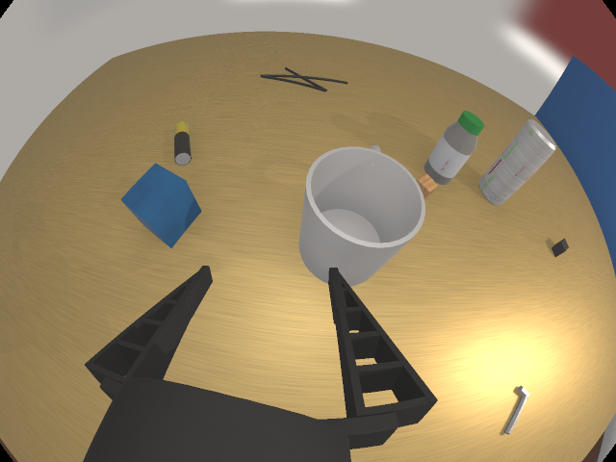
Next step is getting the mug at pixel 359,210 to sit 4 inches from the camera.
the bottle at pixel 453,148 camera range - 8.7 inches
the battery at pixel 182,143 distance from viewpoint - 9.4 inches
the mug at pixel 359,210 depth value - 8.8 inches
